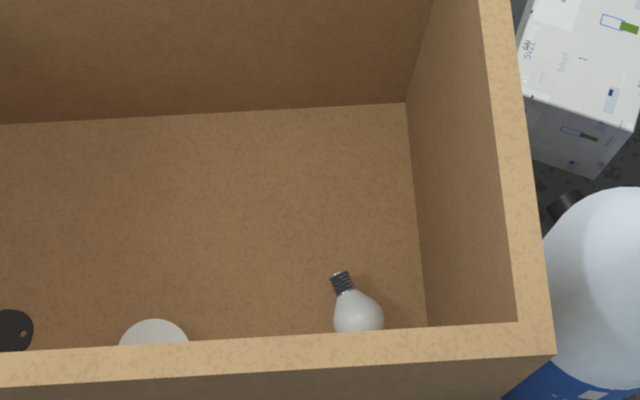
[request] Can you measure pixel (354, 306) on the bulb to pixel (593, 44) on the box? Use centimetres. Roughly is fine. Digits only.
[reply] 18
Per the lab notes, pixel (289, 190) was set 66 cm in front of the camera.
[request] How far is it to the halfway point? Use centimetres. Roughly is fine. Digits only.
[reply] 33
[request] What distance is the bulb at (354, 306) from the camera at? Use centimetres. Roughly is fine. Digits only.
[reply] 61
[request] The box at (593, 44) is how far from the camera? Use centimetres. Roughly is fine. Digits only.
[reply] 61
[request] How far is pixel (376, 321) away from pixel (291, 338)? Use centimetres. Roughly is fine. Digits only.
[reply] 20
